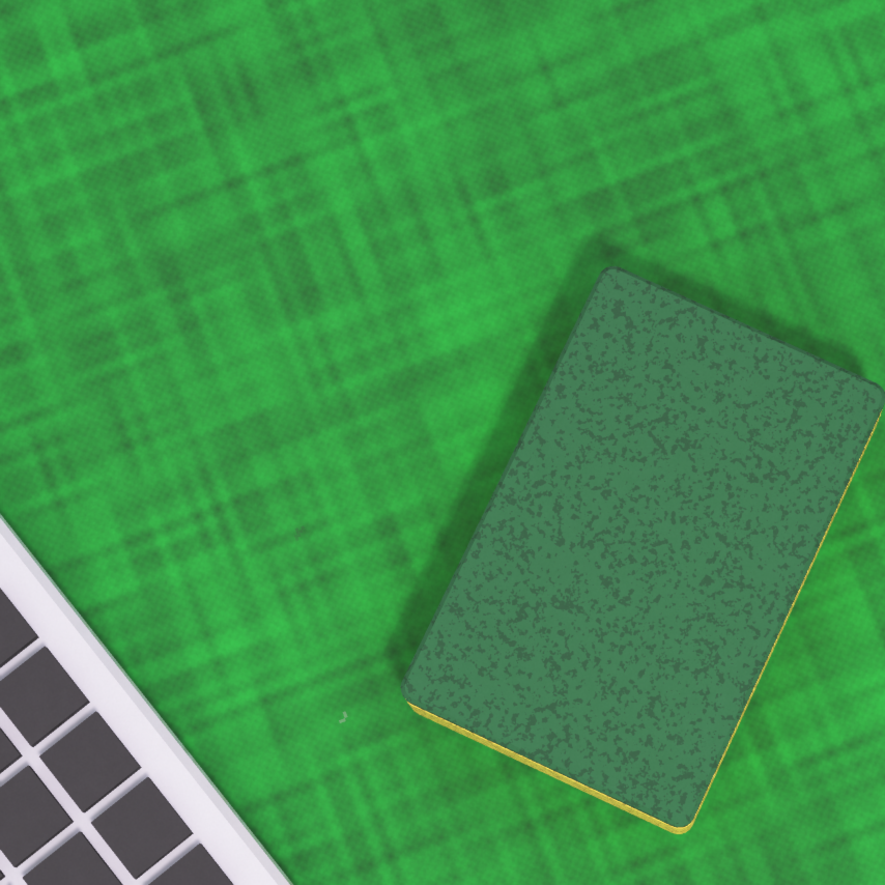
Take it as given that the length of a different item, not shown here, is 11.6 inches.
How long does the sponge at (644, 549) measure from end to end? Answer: Roughly 4.4 inches
